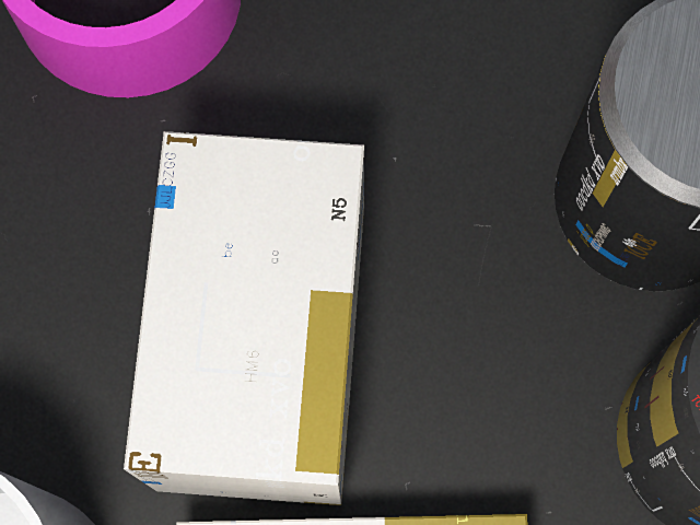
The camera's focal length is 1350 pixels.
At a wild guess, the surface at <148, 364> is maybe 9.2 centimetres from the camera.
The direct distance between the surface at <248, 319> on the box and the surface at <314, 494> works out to 6.8 centimetres.
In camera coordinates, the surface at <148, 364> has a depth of 43.2 centimetres.
